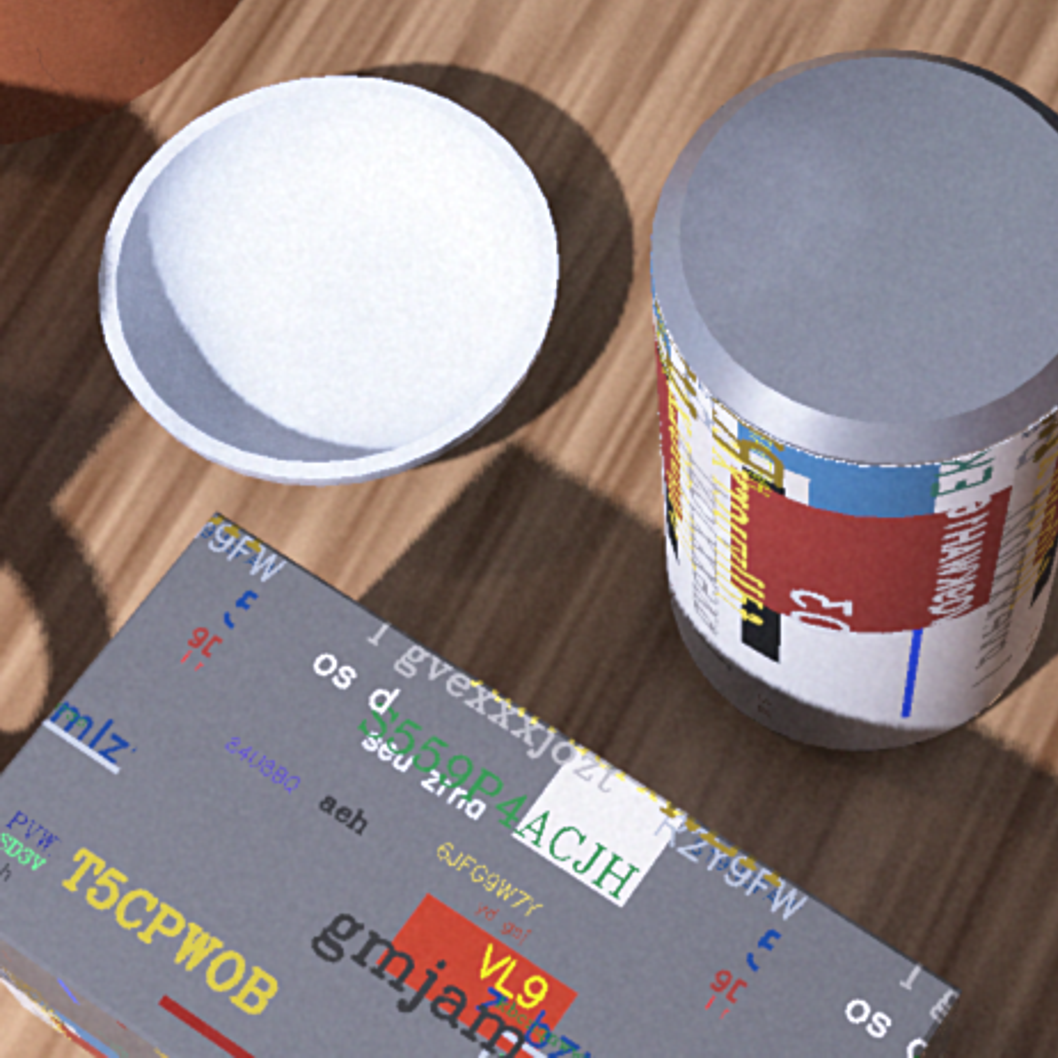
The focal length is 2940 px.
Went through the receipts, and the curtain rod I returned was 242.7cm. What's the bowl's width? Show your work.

Distance ≈ 51.6 cm
Endpoints: (99, 280), (555, 280)
Apparent size = 555 - 99 = 456 px
Real size = distance * apparent size / focal length = 51.6 * 456 / 2940 = 8.0 cm
